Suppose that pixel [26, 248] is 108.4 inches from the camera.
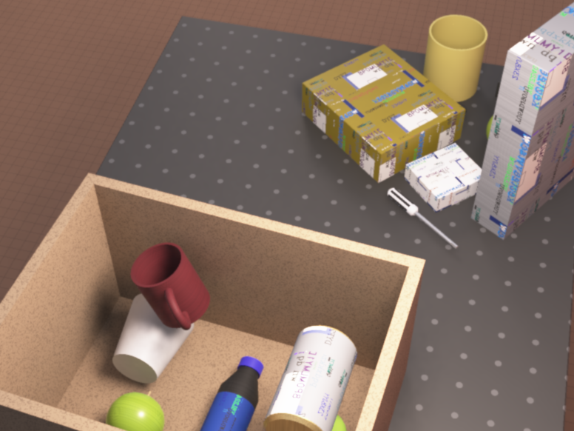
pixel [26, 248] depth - 108.4 inches.
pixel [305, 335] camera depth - 50.1 inches.
